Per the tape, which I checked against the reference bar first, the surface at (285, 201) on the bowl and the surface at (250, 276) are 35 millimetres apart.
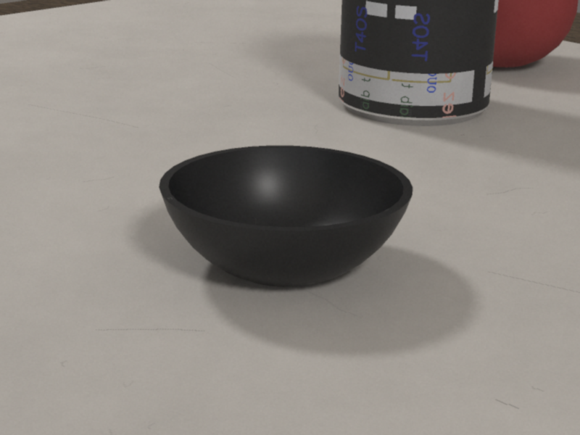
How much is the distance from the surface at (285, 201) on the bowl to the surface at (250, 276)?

35 millimetres.

